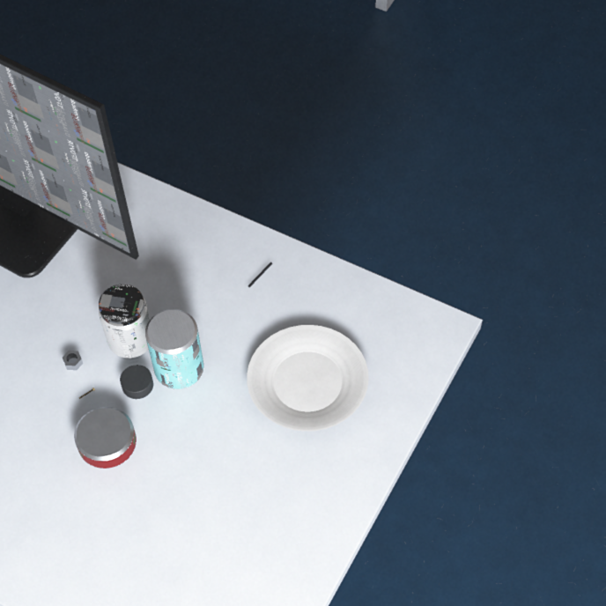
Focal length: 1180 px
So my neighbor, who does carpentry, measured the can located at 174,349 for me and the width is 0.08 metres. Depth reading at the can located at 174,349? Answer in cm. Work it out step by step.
Real size = 8.0 cm, as given
Endpoints: (150, 355), (199, 343)
Size in pixels = sqrt((199 - 150)**2 + (355 - 343)**2) = 50 px
Distance from the camera = focal length * real size / size in pixels = 1180 * 8.0 / 50 = 188.8 cm
